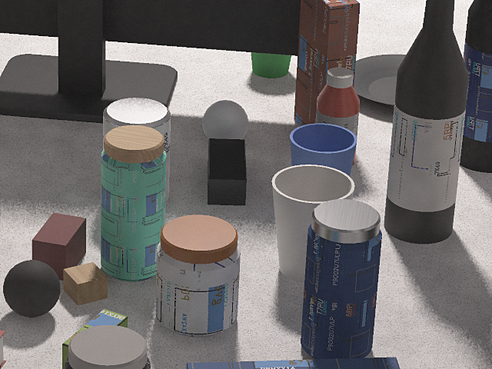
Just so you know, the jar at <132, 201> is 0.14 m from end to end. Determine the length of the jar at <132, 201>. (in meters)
0.14 m
